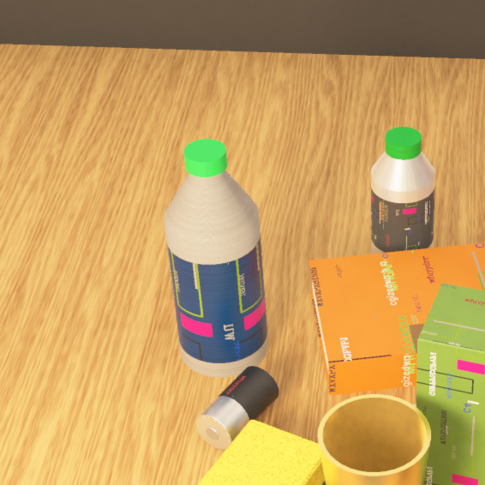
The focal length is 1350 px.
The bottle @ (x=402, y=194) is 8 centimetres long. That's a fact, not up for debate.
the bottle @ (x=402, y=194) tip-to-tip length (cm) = 8
